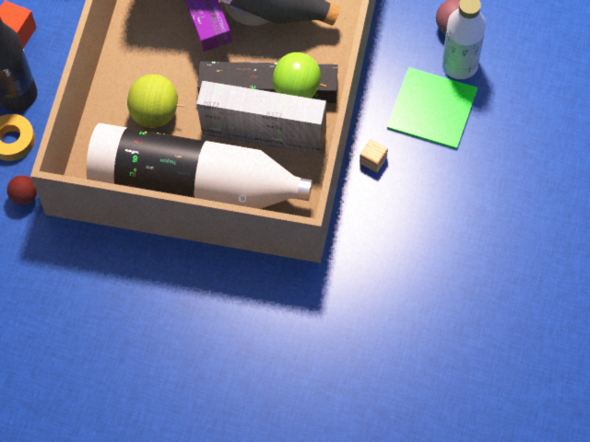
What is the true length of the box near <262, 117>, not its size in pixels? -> 0.18 meters.
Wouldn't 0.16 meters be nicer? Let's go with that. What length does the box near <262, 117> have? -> 0.18 meters.
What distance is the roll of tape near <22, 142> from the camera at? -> 2.05 meters.
